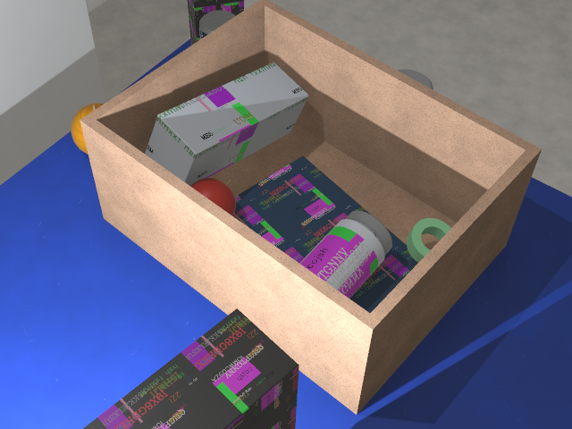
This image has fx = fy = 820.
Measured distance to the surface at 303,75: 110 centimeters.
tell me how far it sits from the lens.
110 centimeters

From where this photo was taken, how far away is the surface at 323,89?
109 centimeters

